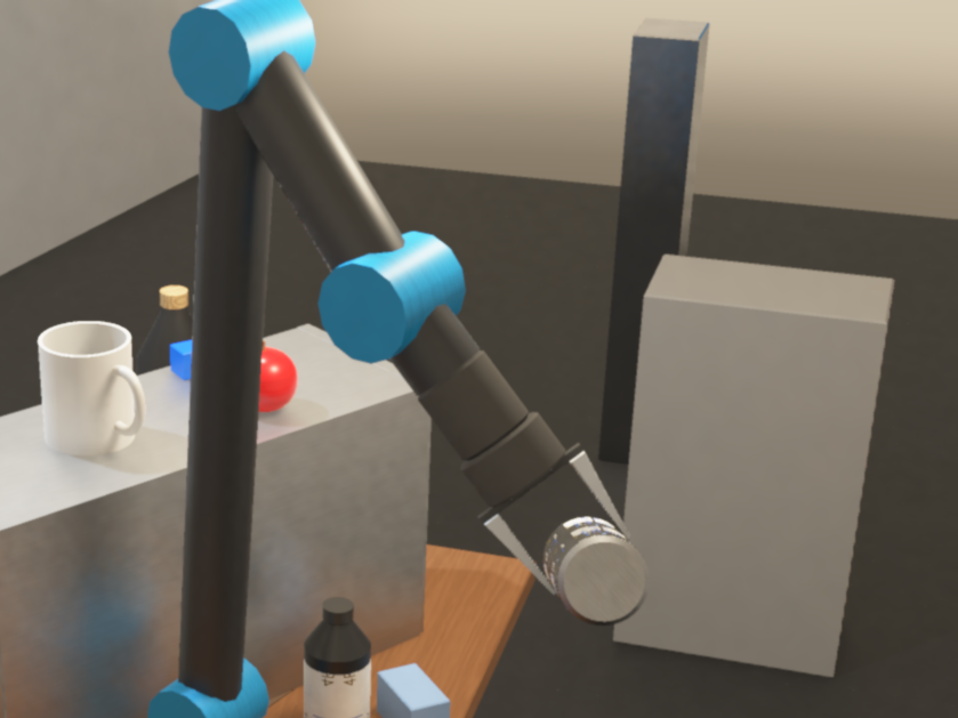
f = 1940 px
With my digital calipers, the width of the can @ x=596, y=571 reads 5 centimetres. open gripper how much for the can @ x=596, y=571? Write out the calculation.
Physical span = 5.0 cm (from the question)
So the width is 5.0 cm.
